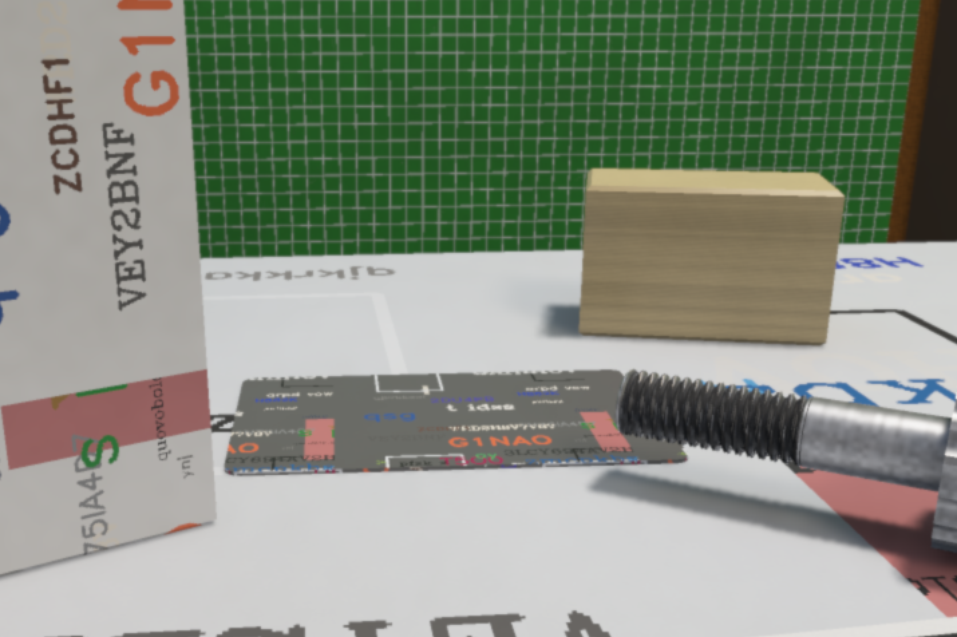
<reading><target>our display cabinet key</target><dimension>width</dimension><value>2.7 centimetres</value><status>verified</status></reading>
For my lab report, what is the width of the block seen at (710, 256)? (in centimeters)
4.1cm
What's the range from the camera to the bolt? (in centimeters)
17.4cm
